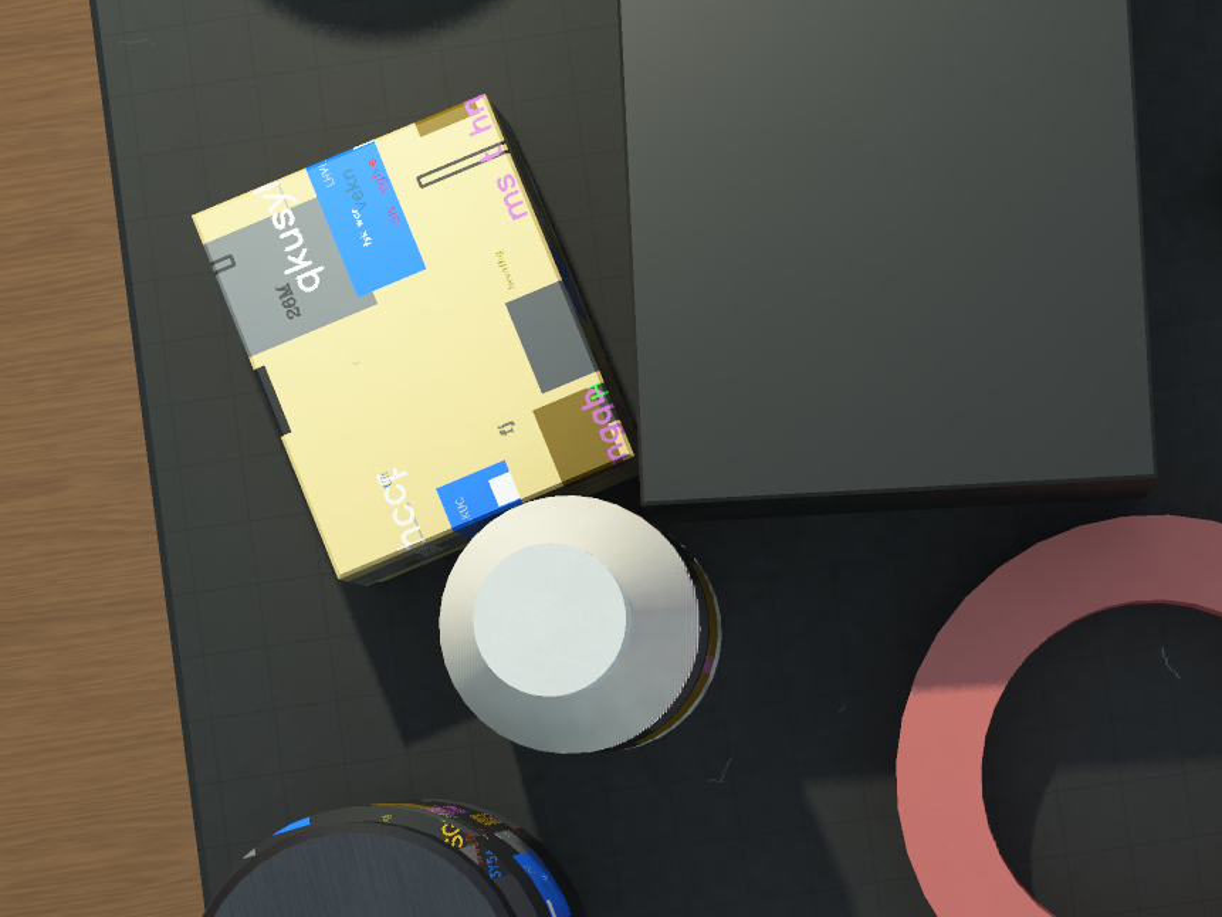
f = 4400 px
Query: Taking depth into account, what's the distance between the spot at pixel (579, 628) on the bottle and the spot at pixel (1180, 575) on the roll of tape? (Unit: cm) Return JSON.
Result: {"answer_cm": 15.4}
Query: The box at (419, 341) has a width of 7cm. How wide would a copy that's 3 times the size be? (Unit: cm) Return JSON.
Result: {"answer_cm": 21}
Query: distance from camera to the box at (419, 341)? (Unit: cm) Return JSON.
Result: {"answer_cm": 93.5}
